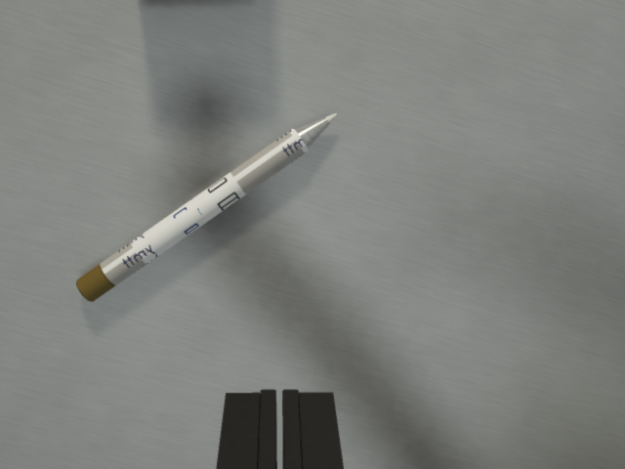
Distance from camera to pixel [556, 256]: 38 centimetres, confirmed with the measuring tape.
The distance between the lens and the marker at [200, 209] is 33.7 centimetres.
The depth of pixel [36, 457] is 35.9 centimetres.
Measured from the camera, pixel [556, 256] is 38 centimetres away.
